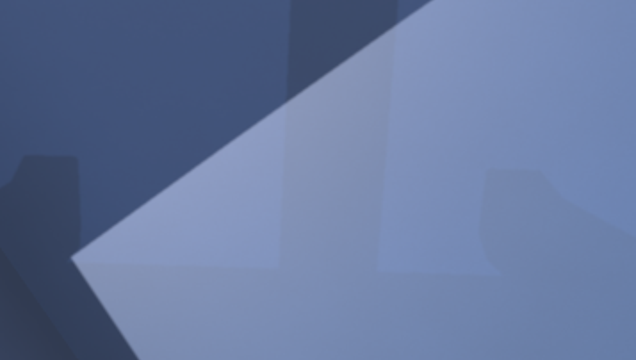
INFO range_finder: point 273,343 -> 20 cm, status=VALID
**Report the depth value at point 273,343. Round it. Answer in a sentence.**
You said it's 20 cm.

